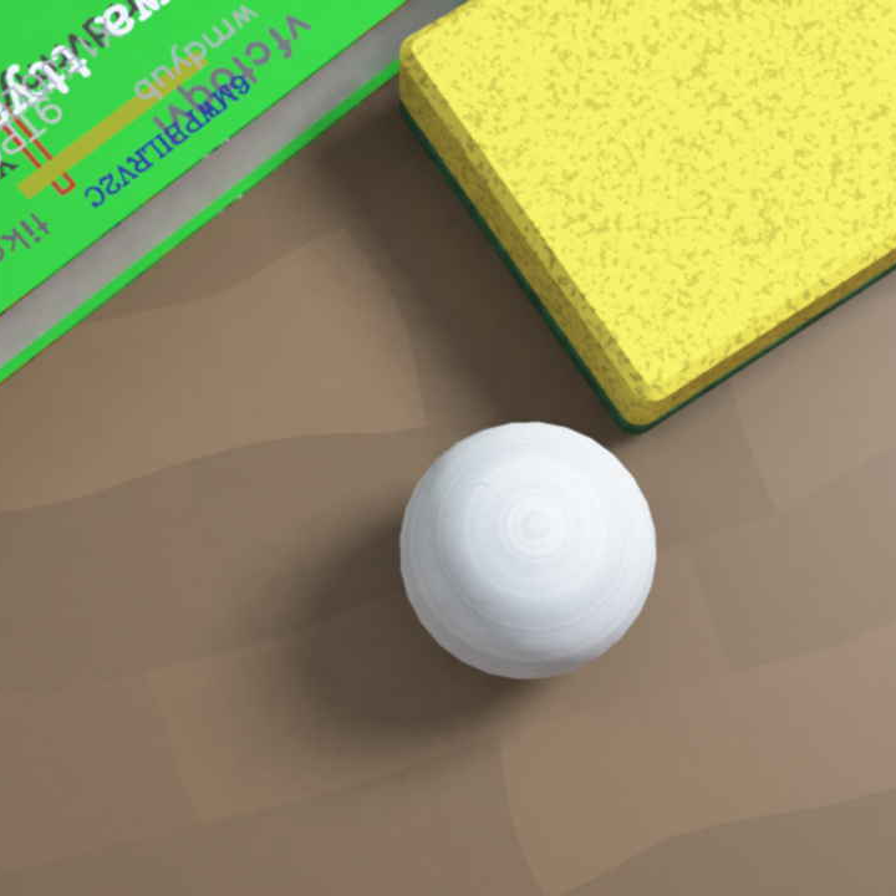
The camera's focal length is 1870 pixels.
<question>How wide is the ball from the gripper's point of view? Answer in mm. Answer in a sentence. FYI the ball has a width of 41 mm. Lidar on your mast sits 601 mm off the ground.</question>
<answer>The span of the ball from edge to edge is 41 mm.</answer>
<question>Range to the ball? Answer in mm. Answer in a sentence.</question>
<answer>The camera sees the ball at a depth of 290 mm.</answer>
